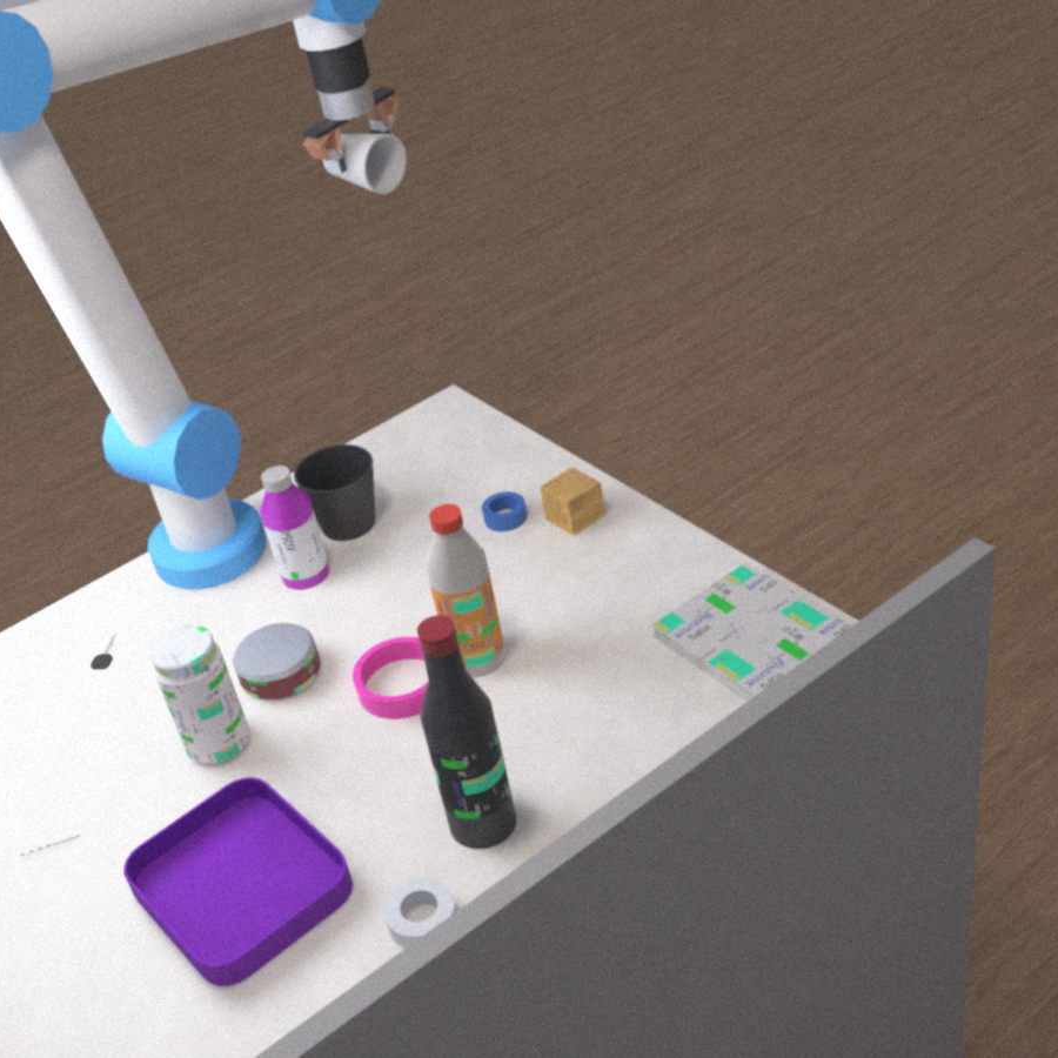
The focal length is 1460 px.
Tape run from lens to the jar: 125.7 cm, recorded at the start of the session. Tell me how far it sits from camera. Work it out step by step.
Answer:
Distance = 125.7 cm (your figure)
So the depth is 125.7 cm.
